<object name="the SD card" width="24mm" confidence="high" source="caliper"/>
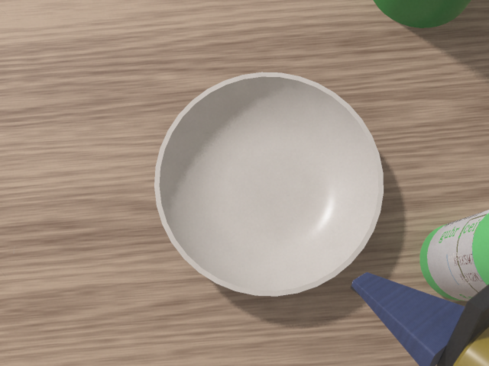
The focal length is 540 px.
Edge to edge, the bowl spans 137mm.
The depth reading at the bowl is 350mm.
